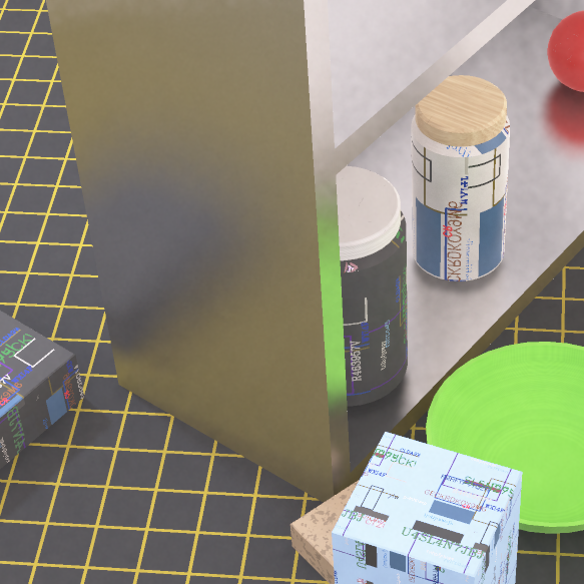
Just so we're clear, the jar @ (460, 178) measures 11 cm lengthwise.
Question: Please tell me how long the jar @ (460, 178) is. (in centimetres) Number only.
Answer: 11

